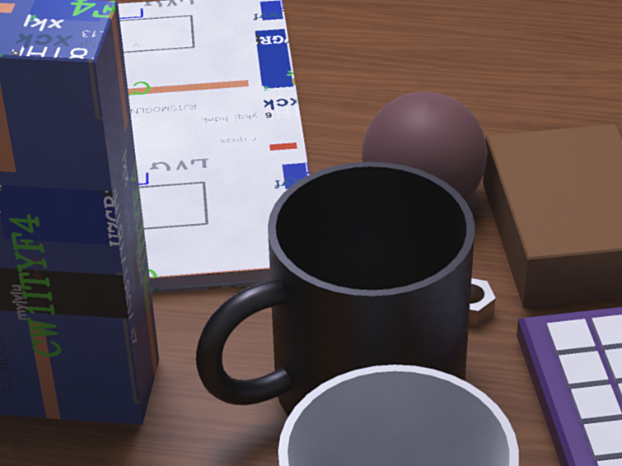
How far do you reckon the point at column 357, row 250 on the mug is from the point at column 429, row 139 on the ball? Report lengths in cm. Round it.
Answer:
7 cm
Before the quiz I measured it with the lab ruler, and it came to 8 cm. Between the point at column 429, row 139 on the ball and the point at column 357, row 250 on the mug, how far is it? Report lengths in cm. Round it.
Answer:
8 cm
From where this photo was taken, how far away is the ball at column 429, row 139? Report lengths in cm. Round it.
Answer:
80 cm
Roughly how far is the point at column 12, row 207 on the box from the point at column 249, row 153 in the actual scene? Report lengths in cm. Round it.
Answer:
24 cm
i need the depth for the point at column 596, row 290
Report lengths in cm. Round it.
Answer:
79 cm
